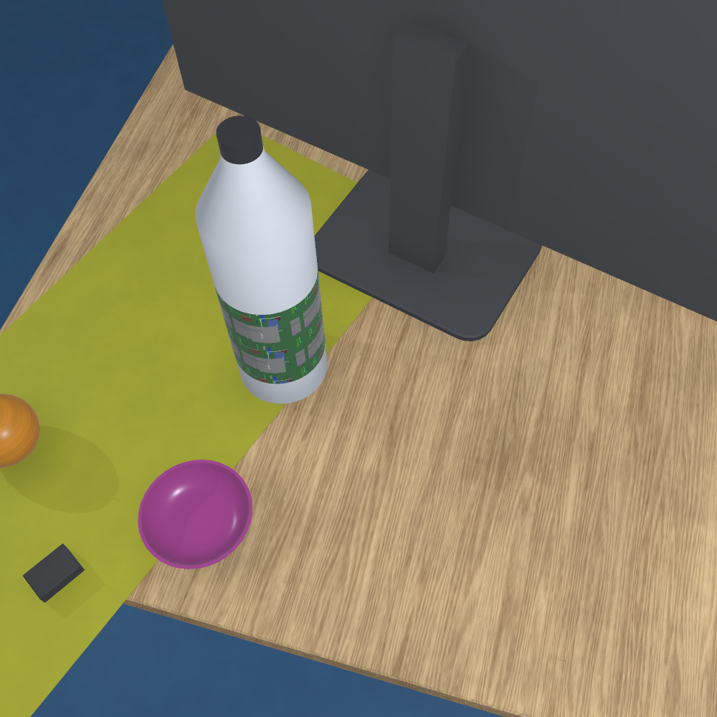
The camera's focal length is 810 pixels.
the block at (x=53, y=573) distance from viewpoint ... 69 centimetres
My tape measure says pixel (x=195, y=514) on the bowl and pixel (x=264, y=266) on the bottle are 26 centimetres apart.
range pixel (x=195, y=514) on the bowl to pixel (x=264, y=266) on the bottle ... 26 centimetres
